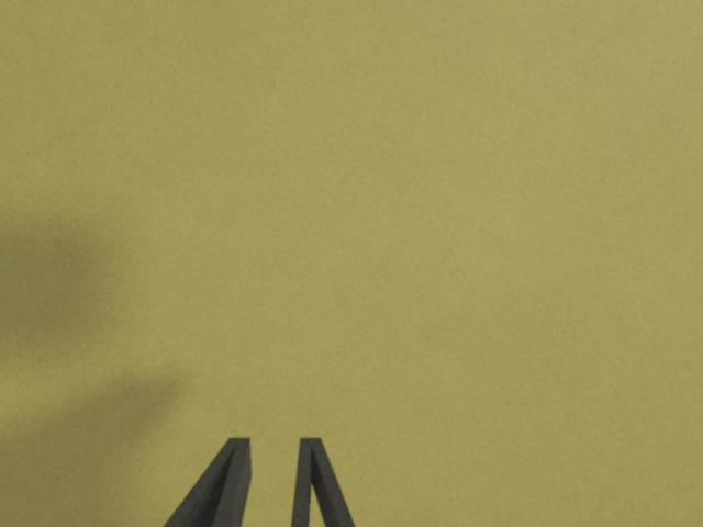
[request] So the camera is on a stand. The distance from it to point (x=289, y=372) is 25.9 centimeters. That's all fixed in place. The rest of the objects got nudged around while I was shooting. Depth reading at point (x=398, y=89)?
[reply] ~21.8 centimeters
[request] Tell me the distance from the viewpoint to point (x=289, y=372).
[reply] 25.9 centimeters
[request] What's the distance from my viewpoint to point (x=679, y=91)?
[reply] ~21.8 centimeters
